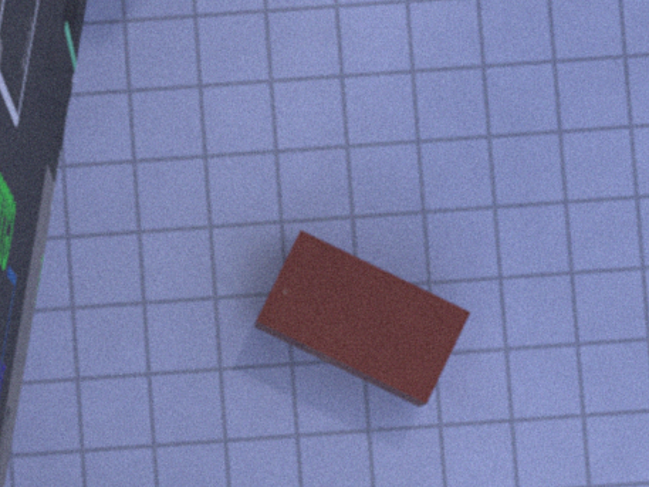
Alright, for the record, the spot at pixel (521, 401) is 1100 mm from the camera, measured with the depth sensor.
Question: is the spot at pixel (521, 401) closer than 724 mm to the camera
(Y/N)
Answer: N

